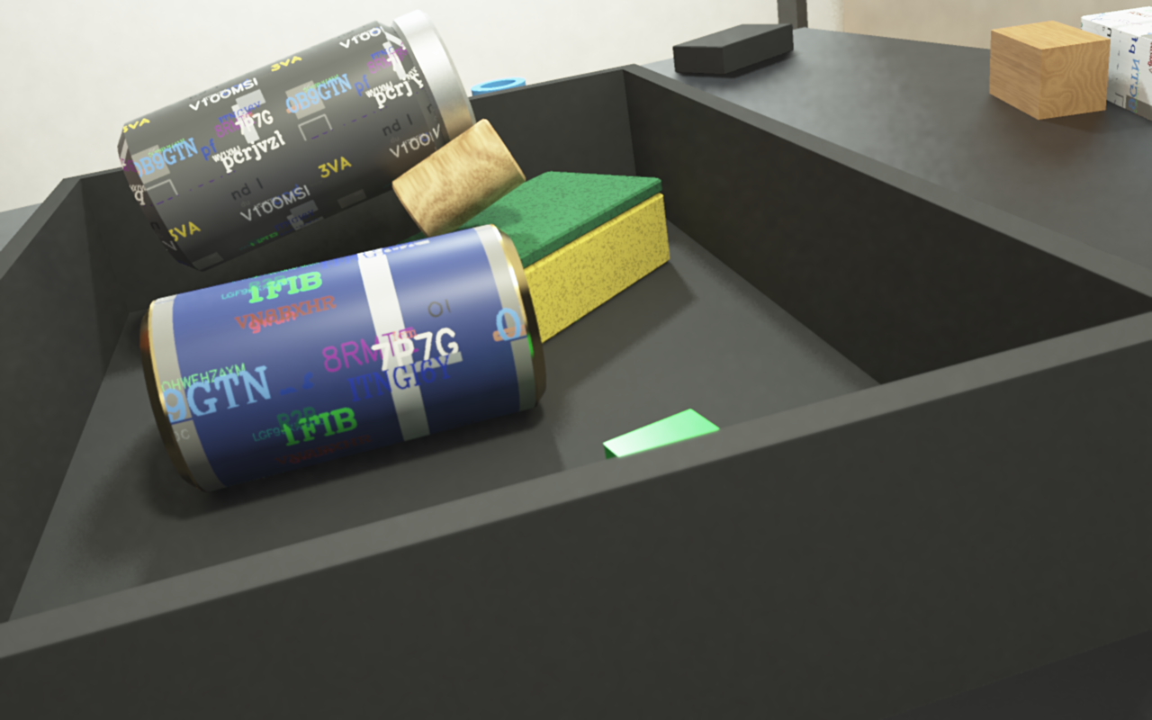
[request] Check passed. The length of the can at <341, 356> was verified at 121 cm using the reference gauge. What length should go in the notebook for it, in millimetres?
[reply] It looks closer to 121 millimeters, so I'd double-check that 121 cm.
